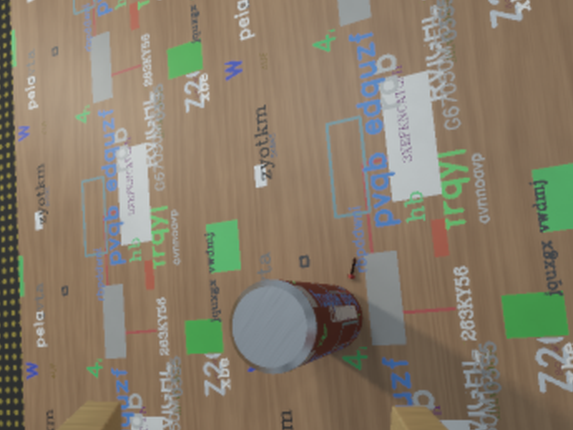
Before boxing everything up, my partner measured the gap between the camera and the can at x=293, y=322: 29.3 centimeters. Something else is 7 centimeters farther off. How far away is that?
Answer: 36.3 centimeters
